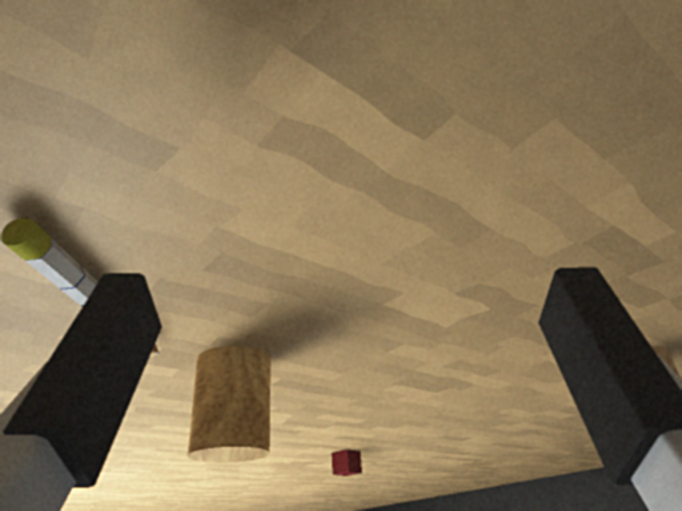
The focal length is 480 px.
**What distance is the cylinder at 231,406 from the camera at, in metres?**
0.206 m.

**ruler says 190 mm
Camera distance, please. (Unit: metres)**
0.19 m.

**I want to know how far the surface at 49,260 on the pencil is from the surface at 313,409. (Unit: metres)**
0.204 m.

